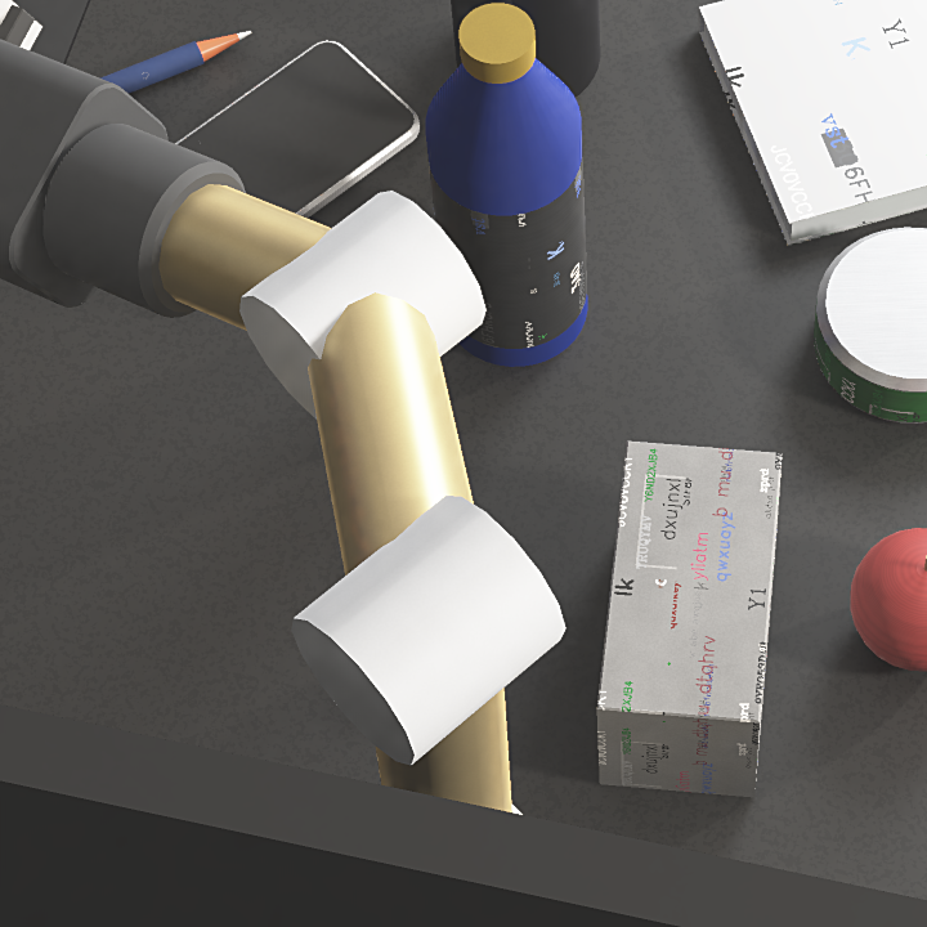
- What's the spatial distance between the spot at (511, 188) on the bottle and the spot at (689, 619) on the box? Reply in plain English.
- Close to 0.19 m.
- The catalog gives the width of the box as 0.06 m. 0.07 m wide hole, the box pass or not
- Yes.
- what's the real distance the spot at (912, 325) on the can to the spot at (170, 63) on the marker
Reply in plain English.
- It comes to 0.35 m.
